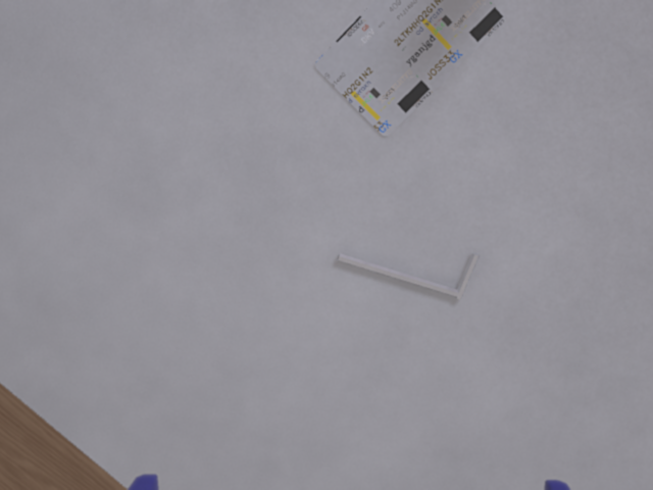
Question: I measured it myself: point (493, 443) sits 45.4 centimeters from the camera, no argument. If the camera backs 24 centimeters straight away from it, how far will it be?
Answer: 69.4 centimeters

